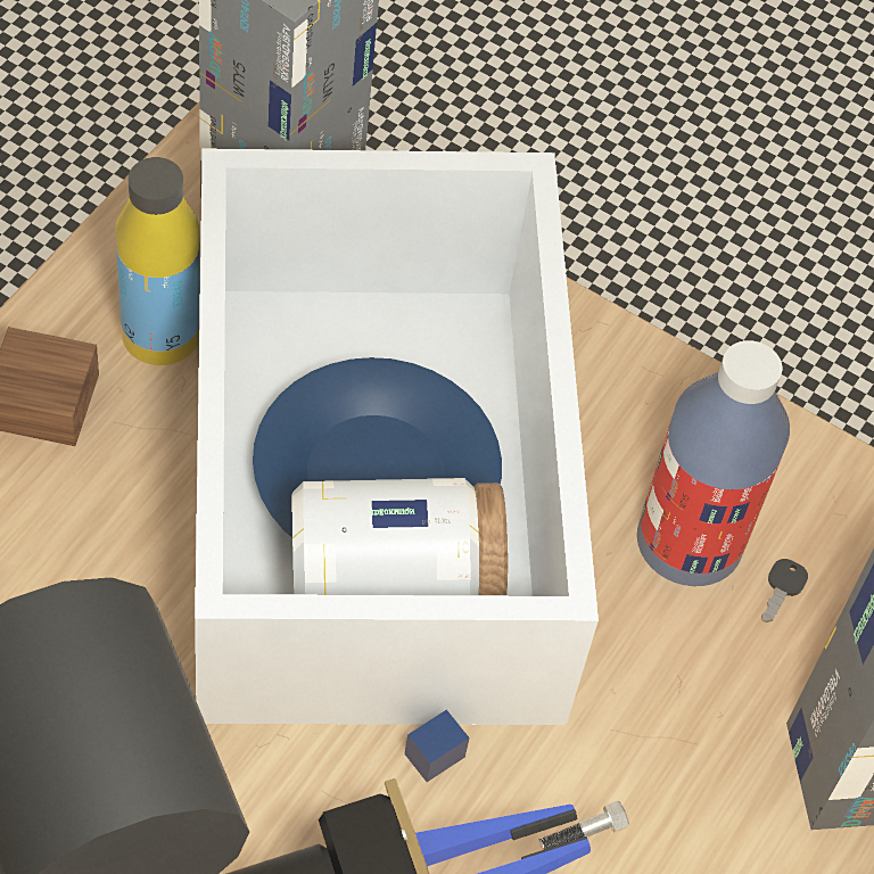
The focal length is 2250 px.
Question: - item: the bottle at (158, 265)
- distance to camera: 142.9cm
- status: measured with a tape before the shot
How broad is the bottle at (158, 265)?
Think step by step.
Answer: Distance = 142.9 cm (from the question)
Edge pixels: (117, 262), (199, 259)
Apparent size = √((199 − 117)² + (262 − 259)²) = 82 px
Real size = distance × apparent size ÷ focal length = 142.9 × 82 ÷ 2250 = 5.2 cm
